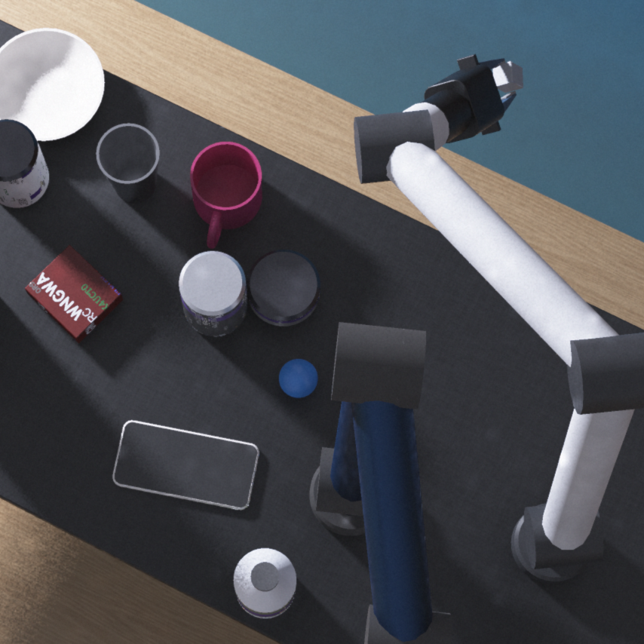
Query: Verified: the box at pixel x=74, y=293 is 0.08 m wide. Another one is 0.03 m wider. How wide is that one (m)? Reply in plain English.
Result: It works out to 0.11 m.
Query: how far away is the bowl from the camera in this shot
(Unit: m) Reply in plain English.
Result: The distance between the lens and the bowl is 1.92 m.
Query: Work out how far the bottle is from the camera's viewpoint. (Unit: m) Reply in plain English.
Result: Seen from the camera, the bottle lies at a depth of 1.68 m.
